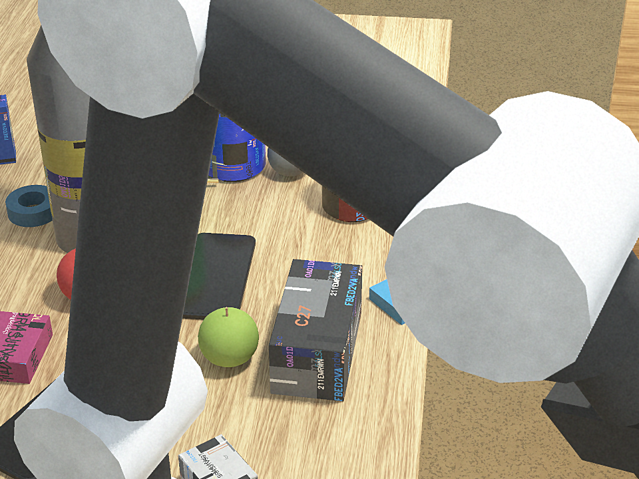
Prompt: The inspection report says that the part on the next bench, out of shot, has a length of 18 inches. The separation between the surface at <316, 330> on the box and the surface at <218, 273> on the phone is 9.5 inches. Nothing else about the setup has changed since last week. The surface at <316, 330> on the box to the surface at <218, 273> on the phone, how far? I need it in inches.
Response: 9.5

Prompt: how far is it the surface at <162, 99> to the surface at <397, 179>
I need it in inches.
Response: 7

